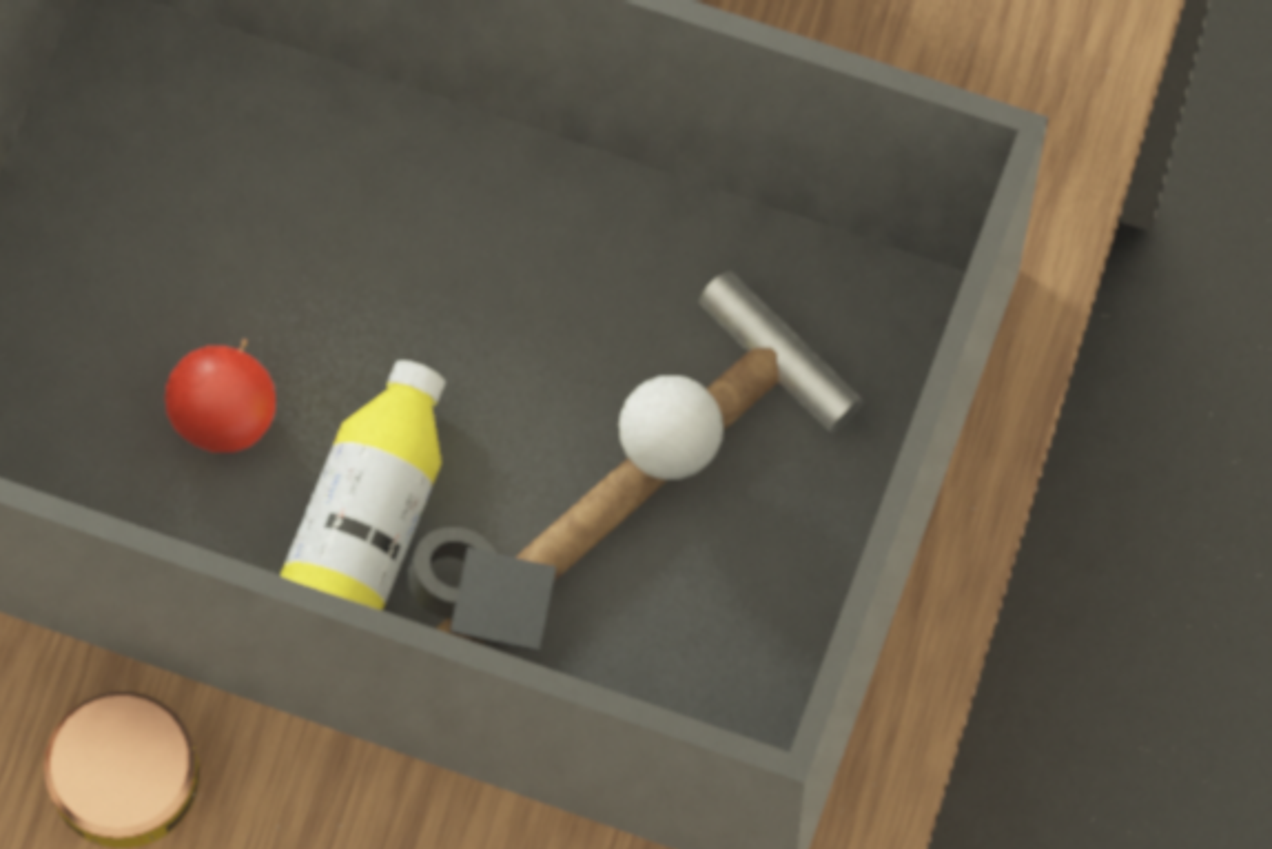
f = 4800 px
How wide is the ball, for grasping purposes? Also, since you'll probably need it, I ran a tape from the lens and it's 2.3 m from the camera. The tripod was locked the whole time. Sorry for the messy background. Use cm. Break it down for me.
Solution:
Distance ~ 230.0 cm (given)
Edge pixels: (621, 427), (721, 427)
Apparent size = 721 - 621 = 100 px
Physical size = distance * apparent size / focal length = 230.0 * 100 / 4800 = 4.8 cm
